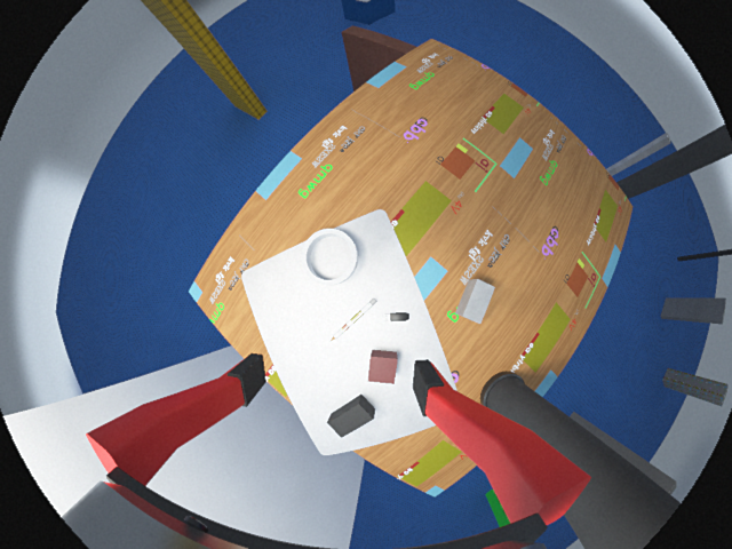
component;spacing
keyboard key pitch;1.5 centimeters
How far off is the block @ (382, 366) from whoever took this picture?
Approx. 34.9 centimeters
